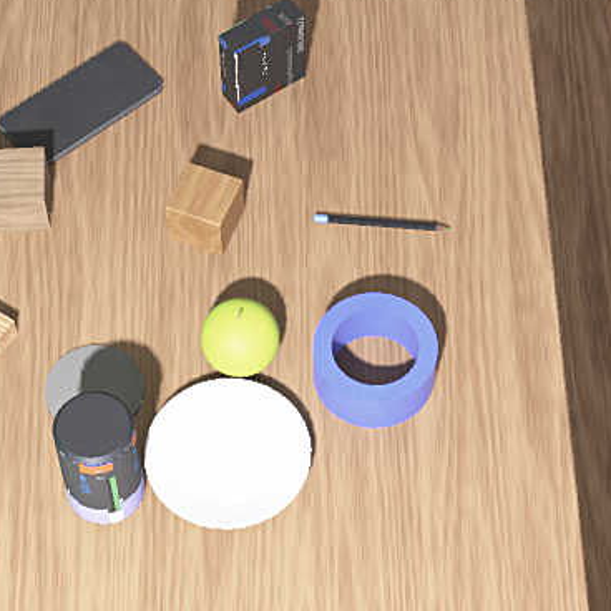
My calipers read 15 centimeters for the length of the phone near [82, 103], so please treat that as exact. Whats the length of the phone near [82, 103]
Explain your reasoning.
True size ≈ 15.0 cm (given)
Answer: 15.0 cm
